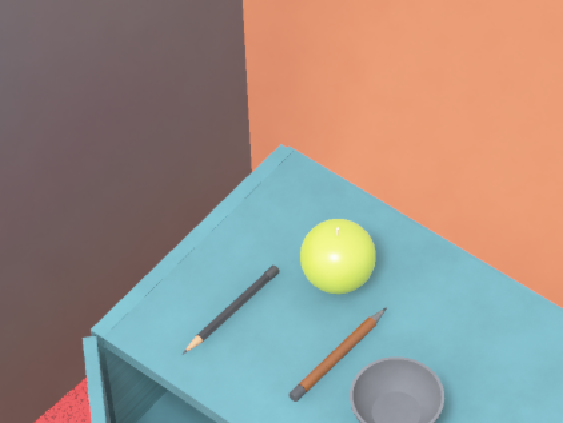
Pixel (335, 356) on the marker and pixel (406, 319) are 9 cm apart.
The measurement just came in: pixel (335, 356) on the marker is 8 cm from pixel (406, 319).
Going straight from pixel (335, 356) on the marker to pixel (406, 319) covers 8 cm.
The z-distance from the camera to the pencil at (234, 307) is 189 cm.
